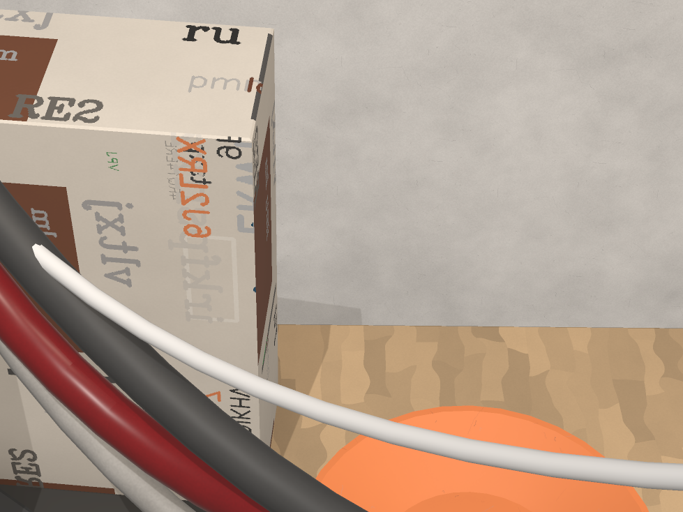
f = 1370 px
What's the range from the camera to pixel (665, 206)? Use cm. roughly 78.1 cm
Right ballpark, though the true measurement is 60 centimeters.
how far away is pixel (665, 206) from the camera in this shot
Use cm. 60 cm
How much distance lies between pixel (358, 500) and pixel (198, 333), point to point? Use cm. roughly 9.3 cm
